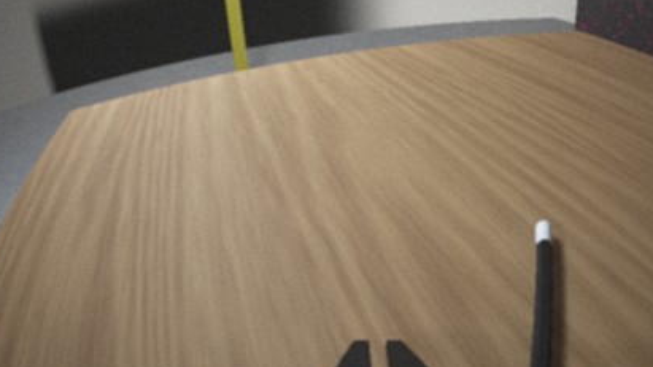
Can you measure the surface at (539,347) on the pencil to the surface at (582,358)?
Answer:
~20 millimeters
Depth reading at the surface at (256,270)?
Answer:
Approximately 187 millimeters.
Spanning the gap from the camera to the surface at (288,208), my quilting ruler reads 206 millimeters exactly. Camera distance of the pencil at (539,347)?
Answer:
It's 115 millimeters away.
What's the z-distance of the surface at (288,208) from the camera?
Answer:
206 millimeters from the camera.
